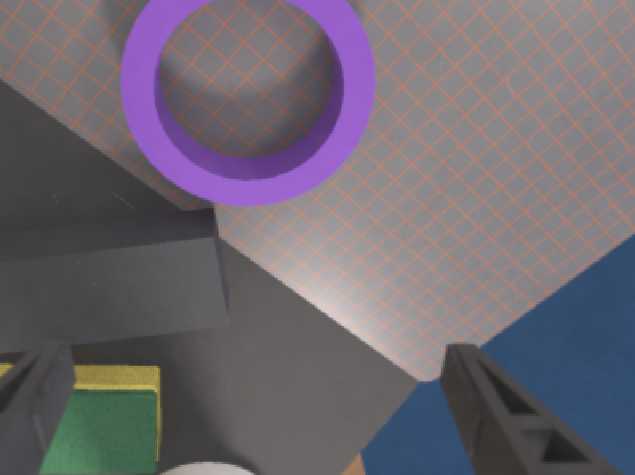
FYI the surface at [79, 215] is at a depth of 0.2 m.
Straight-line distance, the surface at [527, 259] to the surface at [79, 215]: 0.18 m.
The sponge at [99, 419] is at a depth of 0.23 m.
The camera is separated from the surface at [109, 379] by 0.23 m.
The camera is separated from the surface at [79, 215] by 0.2 m.
